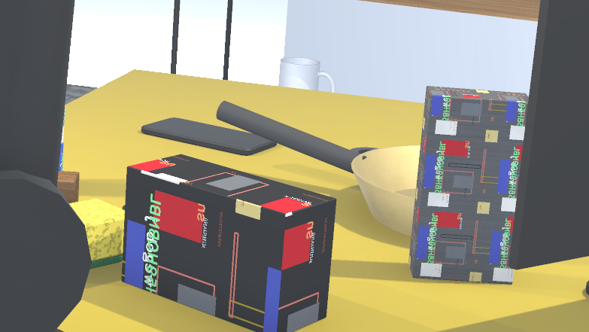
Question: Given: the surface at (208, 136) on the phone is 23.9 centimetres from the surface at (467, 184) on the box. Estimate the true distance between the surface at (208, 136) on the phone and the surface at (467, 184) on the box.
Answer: 23.9 centimetres

